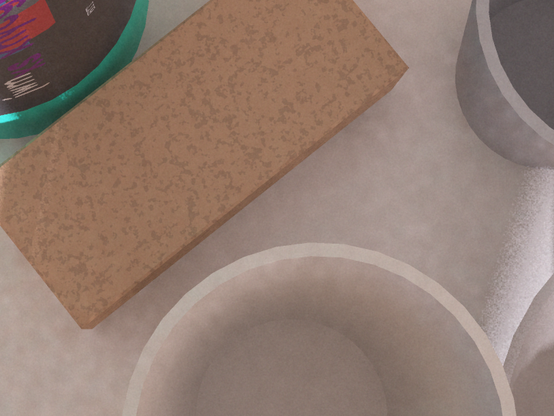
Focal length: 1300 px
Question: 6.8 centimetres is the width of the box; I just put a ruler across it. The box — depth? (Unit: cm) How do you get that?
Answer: Actual span = 6.8 cm (your figure)
Edge pixels: (134, 59), (249, 203)
Span in pixels = √((249 − 134)² + (203 − 59)²) = 184 px
Distance = focal length × actual span ÷ span in pixels = 1300 × 6.8 ÷ 184 = 48.0 cm
